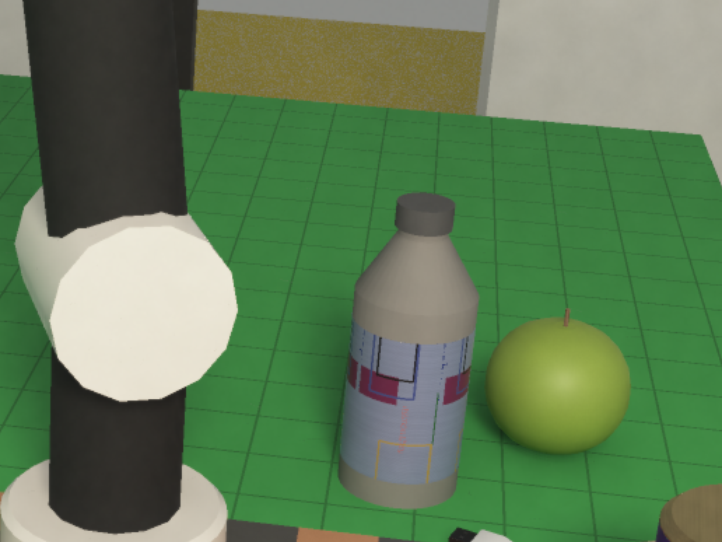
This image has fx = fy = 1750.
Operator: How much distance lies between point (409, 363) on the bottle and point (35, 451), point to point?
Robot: 22 centimeters
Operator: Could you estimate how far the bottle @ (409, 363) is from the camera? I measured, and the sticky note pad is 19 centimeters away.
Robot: 91 centimeters
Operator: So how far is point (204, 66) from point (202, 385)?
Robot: 371 centimeters
